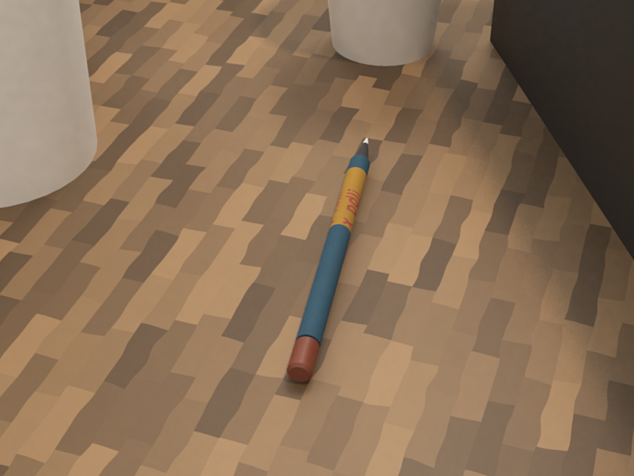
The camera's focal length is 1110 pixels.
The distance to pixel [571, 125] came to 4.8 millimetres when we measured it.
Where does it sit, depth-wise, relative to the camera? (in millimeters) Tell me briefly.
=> That 4.8 millimetres doesn't fit this picture. I'd estimate 456 millimetres.
